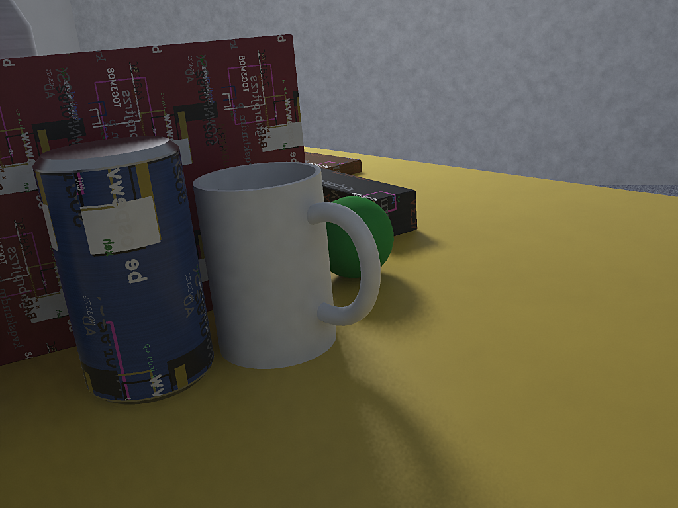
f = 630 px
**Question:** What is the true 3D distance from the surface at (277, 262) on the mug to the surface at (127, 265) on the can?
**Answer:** About 2.8 inches.

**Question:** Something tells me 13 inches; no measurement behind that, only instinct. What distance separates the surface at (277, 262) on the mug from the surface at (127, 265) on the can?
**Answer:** About 2.8 inches.

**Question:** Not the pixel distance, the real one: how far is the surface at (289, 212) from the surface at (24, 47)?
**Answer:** About 10.6 inches.

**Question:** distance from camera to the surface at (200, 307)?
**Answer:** About 12.6 inches.

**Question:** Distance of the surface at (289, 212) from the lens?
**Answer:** About 12.1 inches.

